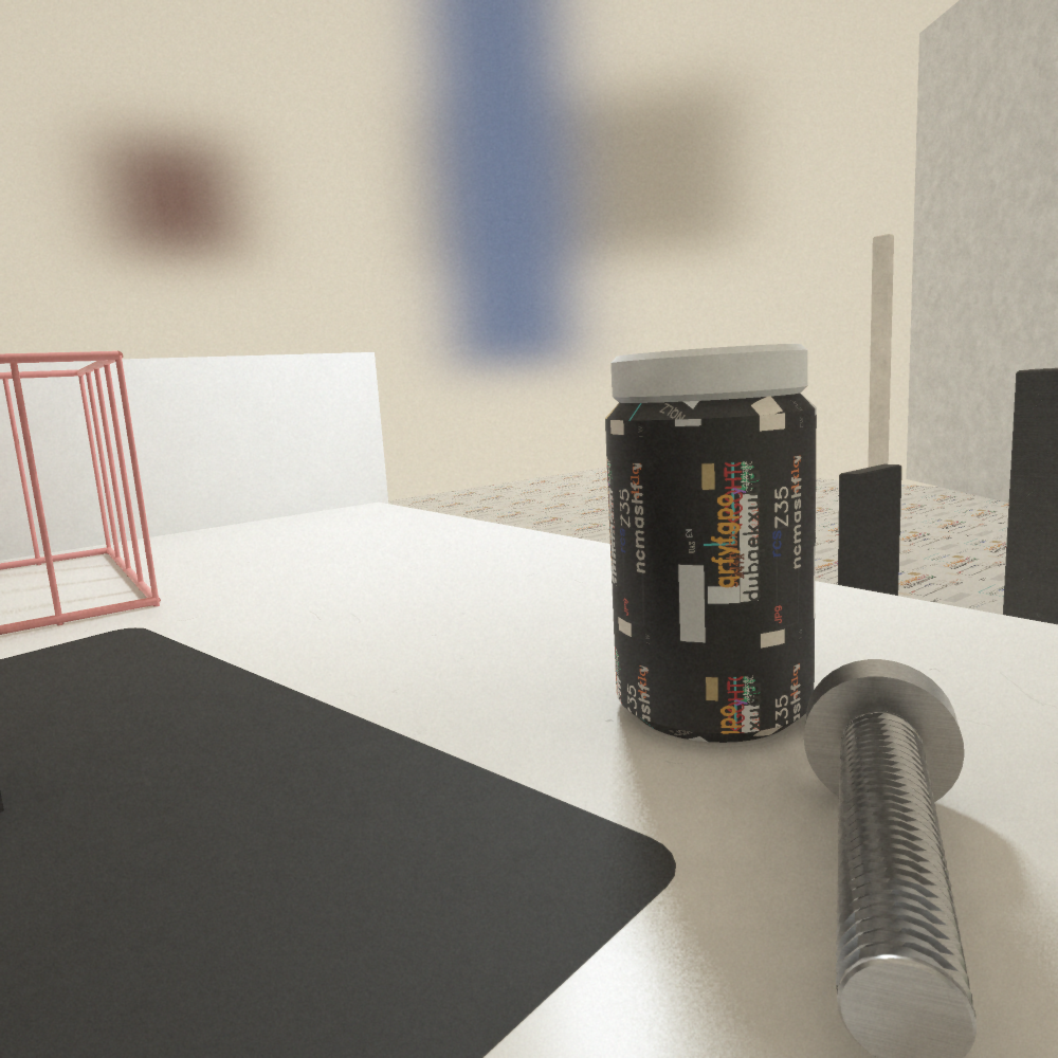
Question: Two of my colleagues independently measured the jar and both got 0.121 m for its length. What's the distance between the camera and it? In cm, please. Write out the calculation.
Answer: True size = 12.1 cm (as stated)
Opposite edges: (707, 348), (724, 742)
Size in the image = sqrt((724 - 707)^2 + (742 - 348)^2) = 394 px
Focal length ≈ 780 px
Depth = focal length * true size / size in the image = 780 * 12.1 / 394 = 24.0 cm
